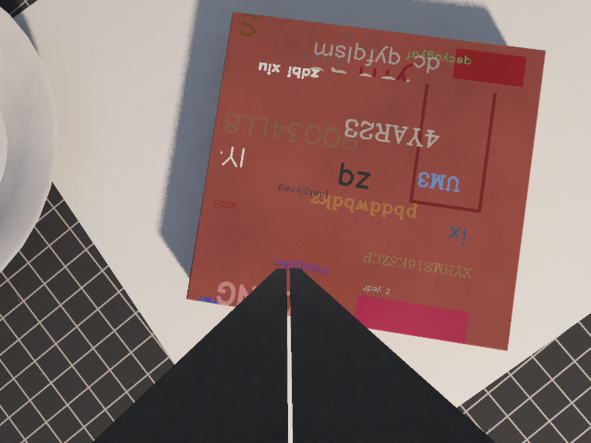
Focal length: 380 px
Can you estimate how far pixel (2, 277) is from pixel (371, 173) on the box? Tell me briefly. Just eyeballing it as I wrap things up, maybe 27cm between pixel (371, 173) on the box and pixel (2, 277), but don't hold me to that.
Just about 21.7cm.
